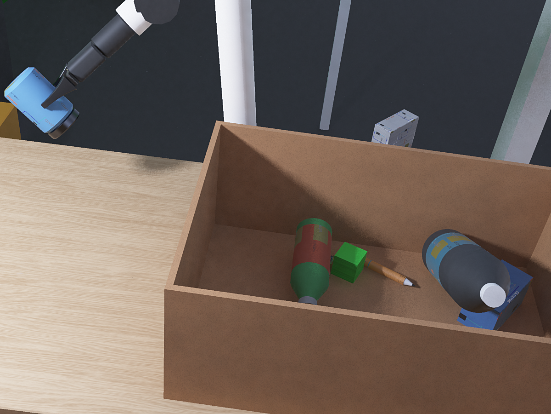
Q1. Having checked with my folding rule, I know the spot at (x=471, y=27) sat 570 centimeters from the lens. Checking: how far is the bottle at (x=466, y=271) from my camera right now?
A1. 128.6 centimeters

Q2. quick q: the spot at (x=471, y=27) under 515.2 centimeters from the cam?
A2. no

